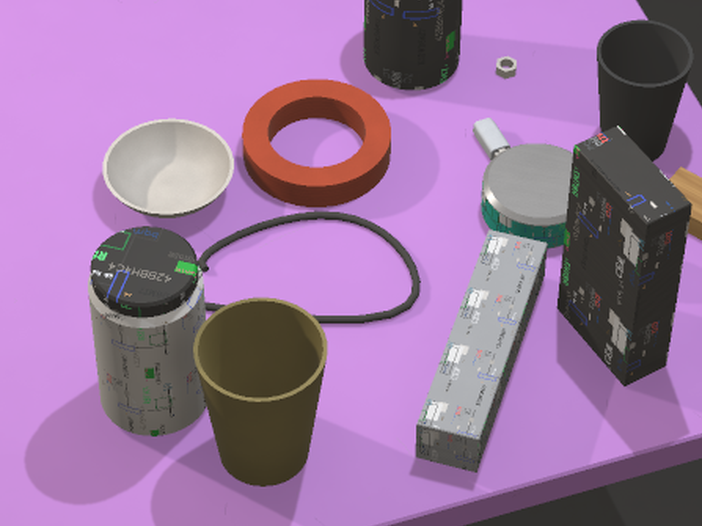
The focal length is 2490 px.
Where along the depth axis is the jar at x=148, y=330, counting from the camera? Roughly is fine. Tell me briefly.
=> The jar at x=148, y=330 sits 5 feet from the camera.
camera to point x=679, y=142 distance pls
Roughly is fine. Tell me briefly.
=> In camera coordinates, point x=679, y=142 has a depth of 6 feet.
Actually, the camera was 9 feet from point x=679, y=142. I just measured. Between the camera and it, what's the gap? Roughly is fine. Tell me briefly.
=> The distance from the camera to point x=679, y=142 is 9 feet.
